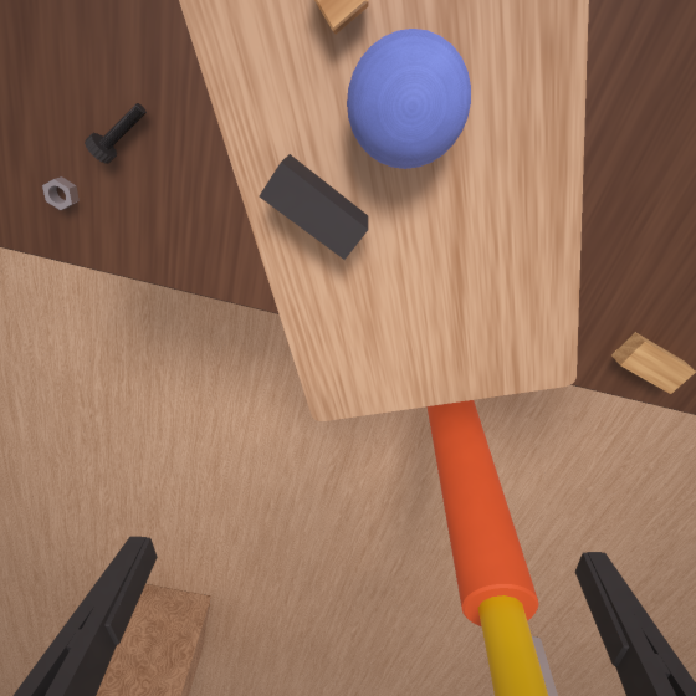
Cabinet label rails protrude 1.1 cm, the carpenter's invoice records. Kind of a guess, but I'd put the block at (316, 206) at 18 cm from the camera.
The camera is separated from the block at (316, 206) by 30.8 cm.
